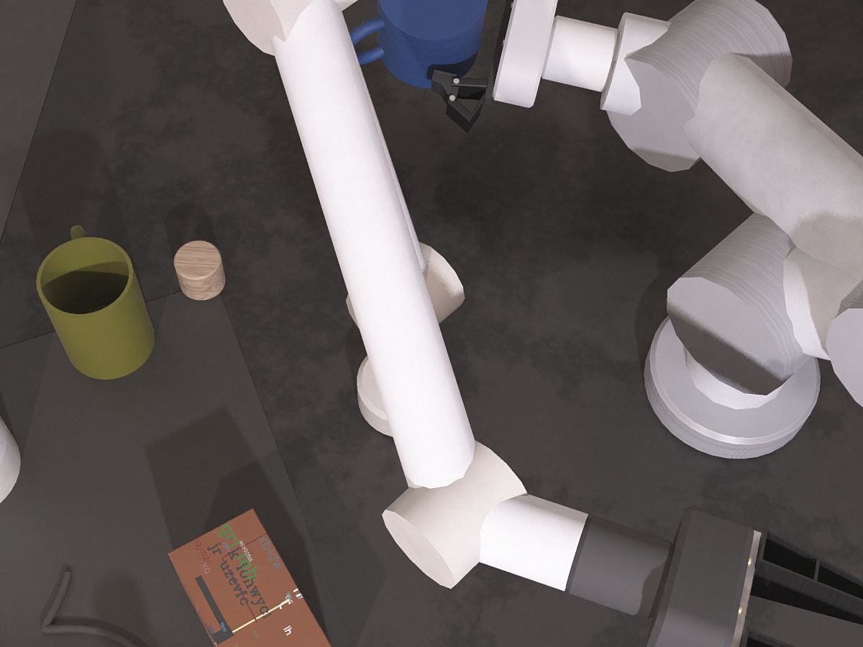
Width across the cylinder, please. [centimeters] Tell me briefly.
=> For the cylinder, the width is 3.8 cm.
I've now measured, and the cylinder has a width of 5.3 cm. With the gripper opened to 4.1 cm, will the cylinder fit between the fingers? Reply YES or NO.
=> NO
